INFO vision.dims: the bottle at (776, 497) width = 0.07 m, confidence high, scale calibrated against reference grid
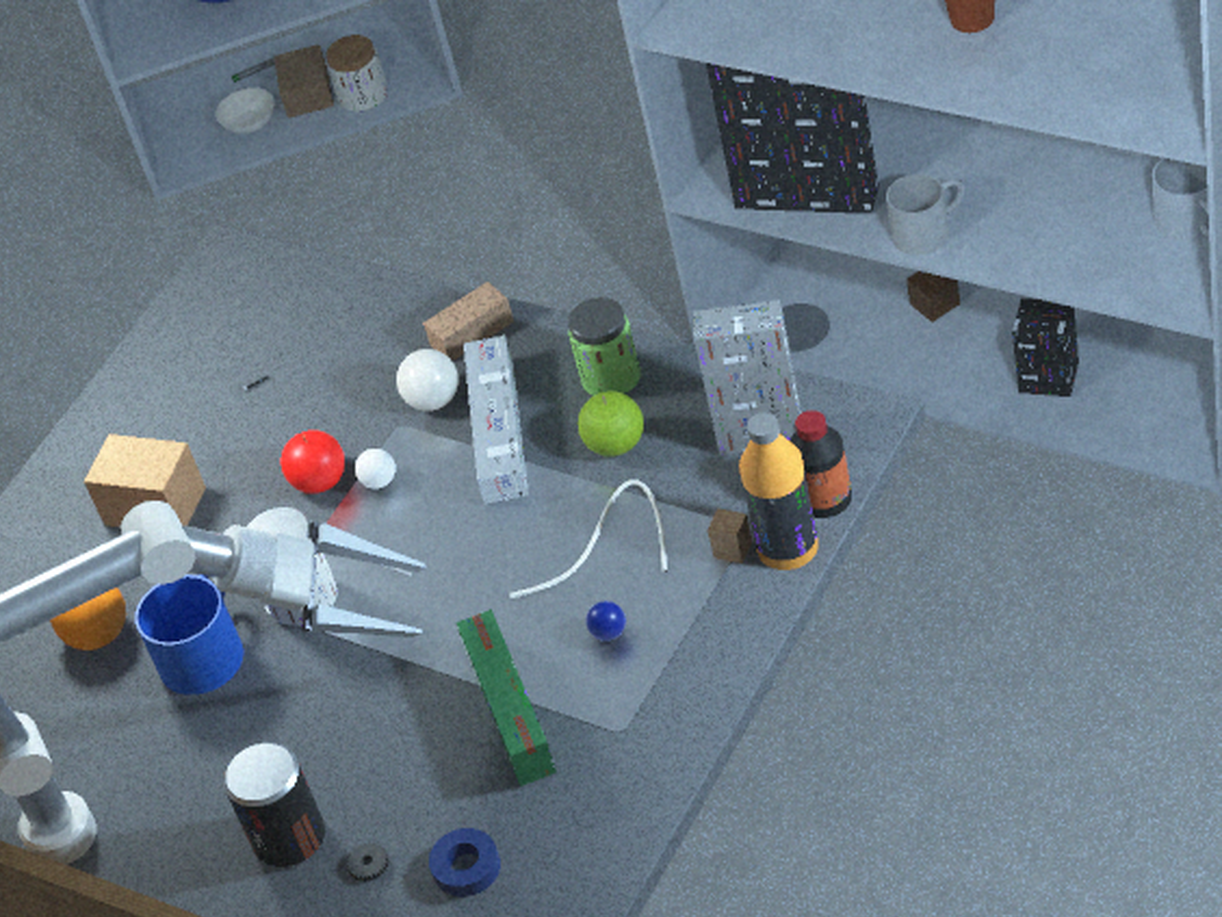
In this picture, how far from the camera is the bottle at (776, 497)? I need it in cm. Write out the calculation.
Actual size: about 7.0 cm (as stated)
Endpoints: (745, 497), (807, 484)
Size in the image = sqrt((807 - 745)^2 + (497 - 484)^2) = 63 px
Focal length: about 2960 px
Distance from the camera = focal length * actual size / size in the image = 2960 * 7.0 / 63 = 328.9 cm
